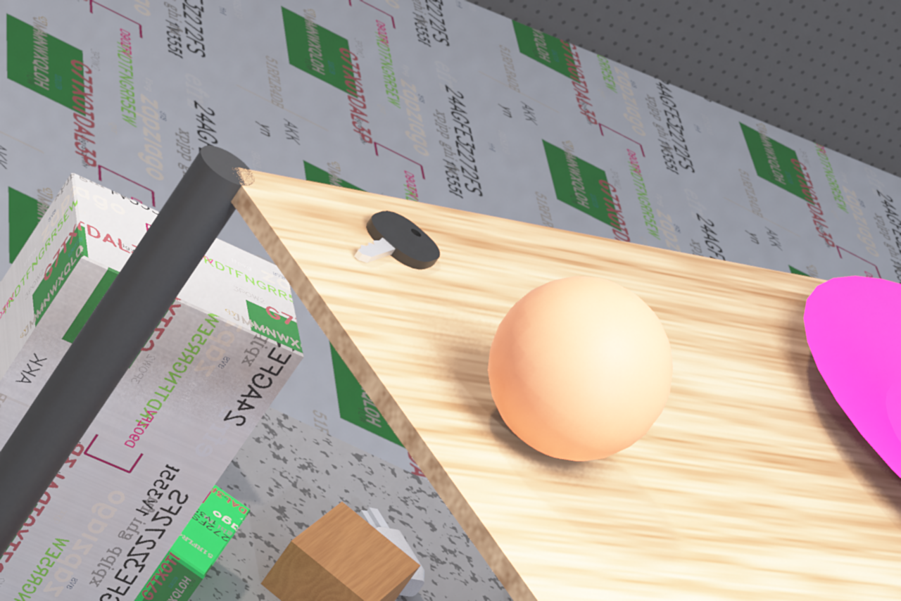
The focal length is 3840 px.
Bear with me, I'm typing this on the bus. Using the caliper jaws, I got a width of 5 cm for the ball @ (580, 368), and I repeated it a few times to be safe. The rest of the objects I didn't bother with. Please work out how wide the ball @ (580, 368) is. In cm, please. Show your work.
True size = 5.0 cm, as given
There's nothing to calculate: the width is 5.0 cm.
